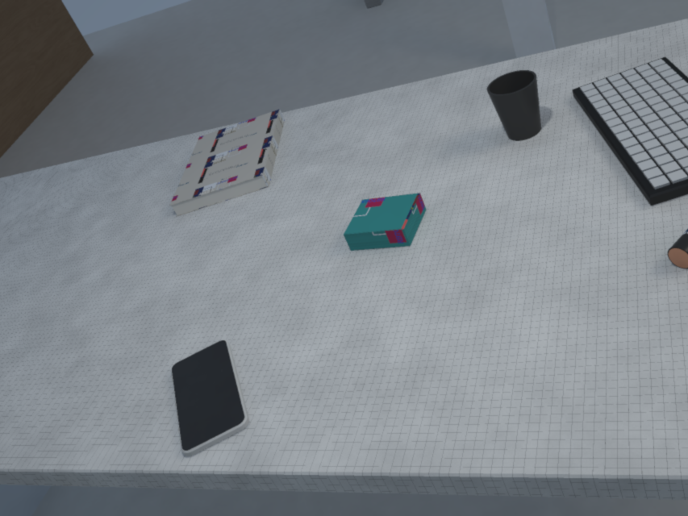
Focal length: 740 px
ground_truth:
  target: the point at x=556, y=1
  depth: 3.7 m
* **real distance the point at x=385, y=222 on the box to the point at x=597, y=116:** 0.364 m
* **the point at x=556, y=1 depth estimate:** 3.7 m
